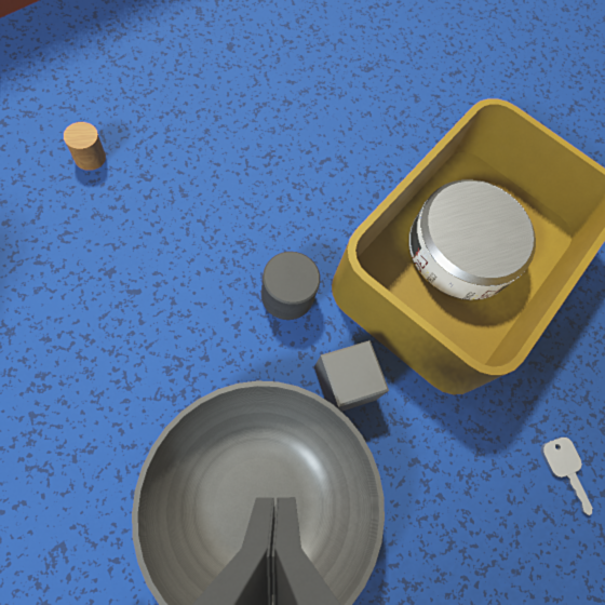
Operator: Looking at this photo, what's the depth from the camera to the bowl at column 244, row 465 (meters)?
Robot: About 0.32 m
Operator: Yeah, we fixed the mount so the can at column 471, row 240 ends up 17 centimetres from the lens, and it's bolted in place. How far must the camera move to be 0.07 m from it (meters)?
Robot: 0.1 m
